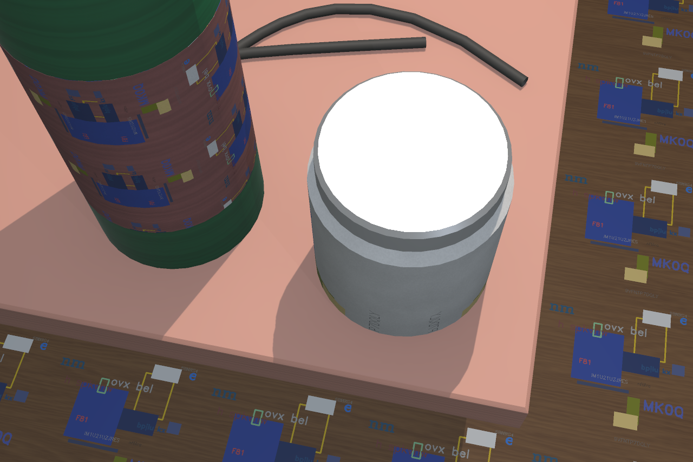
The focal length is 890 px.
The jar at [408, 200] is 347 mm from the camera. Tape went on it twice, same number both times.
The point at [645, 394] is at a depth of 1125 mm.
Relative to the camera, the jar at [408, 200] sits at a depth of 347 mm.
